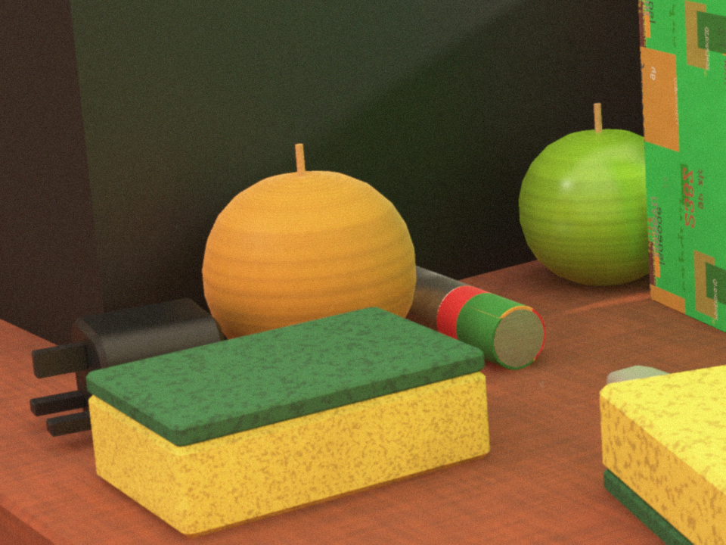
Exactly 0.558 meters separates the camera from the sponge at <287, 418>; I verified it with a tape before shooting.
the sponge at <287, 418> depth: 0.558 meters
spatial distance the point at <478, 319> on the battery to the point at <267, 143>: 0.101 meters
